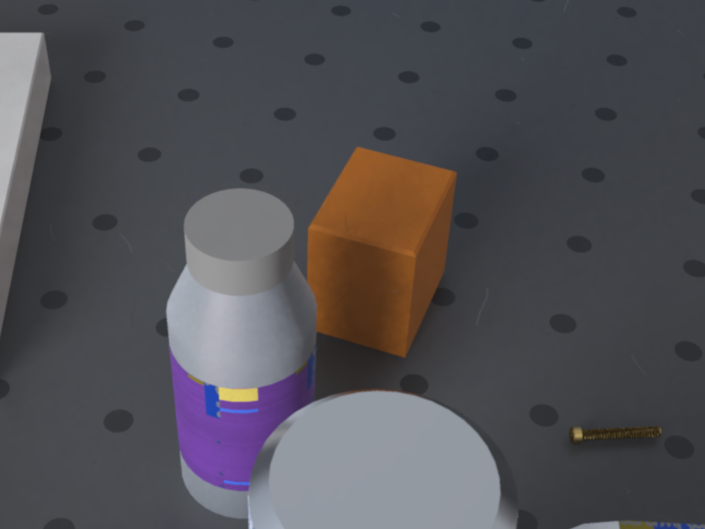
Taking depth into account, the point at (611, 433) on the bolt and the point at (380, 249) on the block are 10 cm apart.
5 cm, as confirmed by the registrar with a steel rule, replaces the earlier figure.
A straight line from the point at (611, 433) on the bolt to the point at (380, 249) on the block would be 5 cm long.
